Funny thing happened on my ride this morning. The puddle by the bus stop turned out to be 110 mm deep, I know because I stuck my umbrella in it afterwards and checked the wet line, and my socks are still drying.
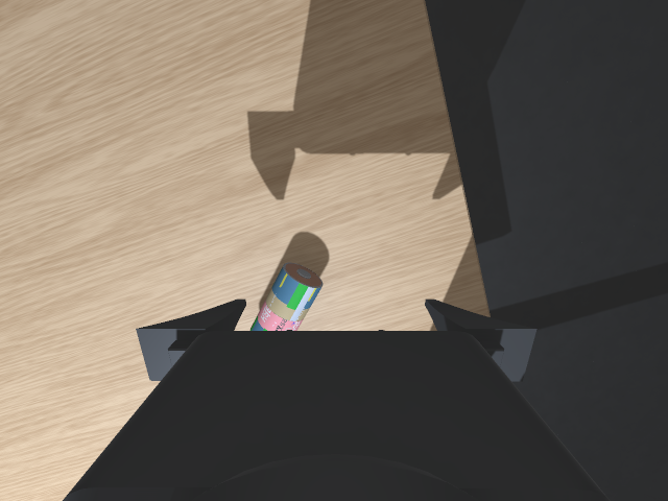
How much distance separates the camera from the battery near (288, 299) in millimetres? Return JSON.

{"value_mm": 180}

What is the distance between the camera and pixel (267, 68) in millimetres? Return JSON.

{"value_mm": 171}

